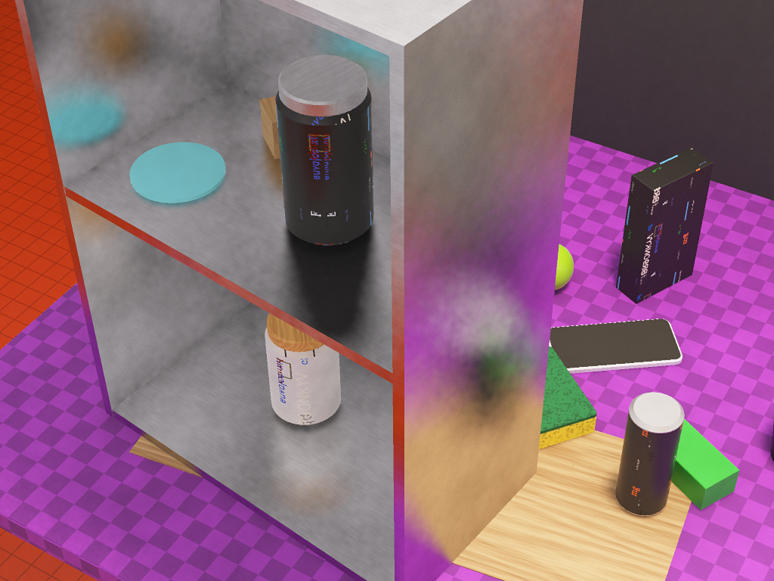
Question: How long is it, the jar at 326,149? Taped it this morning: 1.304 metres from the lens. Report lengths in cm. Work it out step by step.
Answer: Depth: about 130.4 cm (from the question)
Endpoints: (322, 55), (326, 244)
Span in pixels = sqrt((326 - 322)^2 + (244 - 55)^2) = 189 px
Focal length: about 1340 px
Physical span = depth * span in pixels / focal length = 130.4 * 189 / 1340 = 18.4 cm
